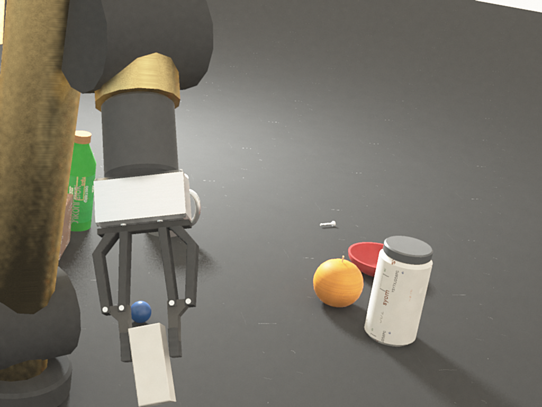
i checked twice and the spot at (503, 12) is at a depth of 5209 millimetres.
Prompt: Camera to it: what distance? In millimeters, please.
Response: The stated value is 5209 millimetres.

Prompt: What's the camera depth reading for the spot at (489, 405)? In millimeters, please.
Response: That's 1227 millimetres.

